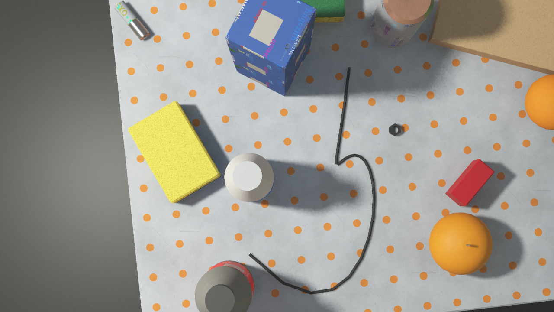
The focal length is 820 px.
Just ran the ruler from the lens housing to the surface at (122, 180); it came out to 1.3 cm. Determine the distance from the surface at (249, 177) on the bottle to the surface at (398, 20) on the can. It comes to 22.5 cm.
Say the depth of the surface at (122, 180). 1.3 cm can't be right. It looks like about 180.6 cm.
